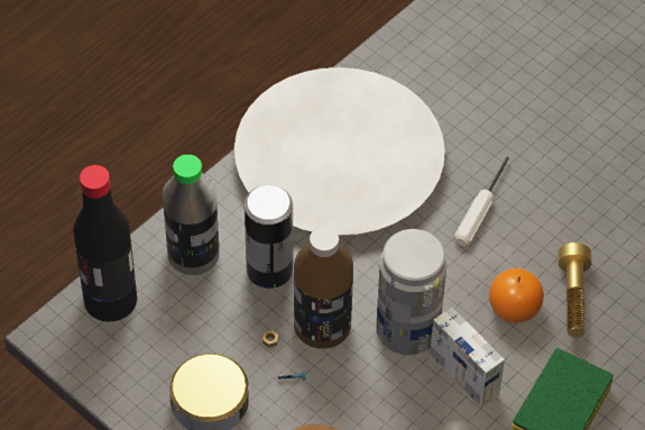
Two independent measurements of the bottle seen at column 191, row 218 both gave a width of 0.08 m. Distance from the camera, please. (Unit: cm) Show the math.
Real size = 8.0 cm (given)
Edges: (164, 216), (216, 213)
Size in the image = sqrt((216 - 164)**2 + (216 - 213)**2) = 52 px
Focal length ~ 2050 px
Depth = focal length * real size / size in the image = 2050 * 8.0 / 52 = 315.4 cm
